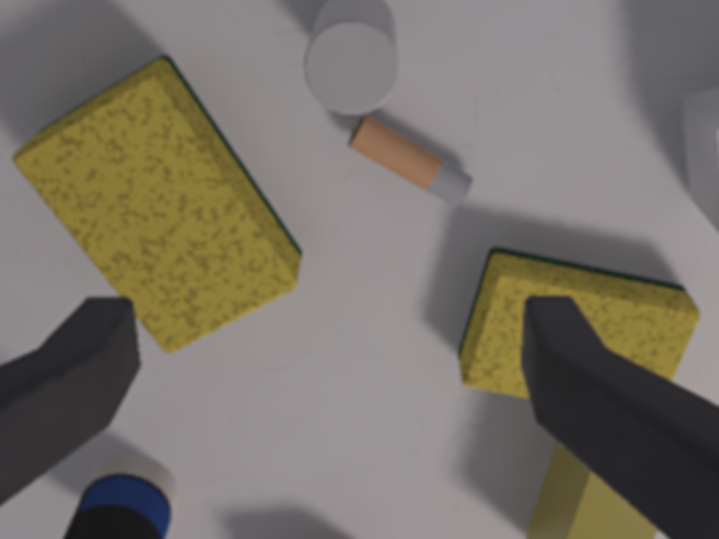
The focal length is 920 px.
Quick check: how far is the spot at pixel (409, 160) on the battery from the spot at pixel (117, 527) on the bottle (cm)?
Measured point to point, the spot at pixel (409, 160) on the battery and the spot at pixel (117, 527) on the bottle are 19.8 centimetres apart.

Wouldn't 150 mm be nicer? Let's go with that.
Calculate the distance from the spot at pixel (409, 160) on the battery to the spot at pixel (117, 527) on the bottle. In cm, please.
From the spot at pixel (409, 160) on the battery to the spot at pixel (117, 527) on the bottle it is 19.8 centimetres.

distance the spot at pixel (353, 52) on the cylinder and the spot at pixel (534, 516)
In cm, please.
From the spot at pixel (353, 52) on the cylinder to the spot at pixel (534, 516) it is 25.7 centimetres.

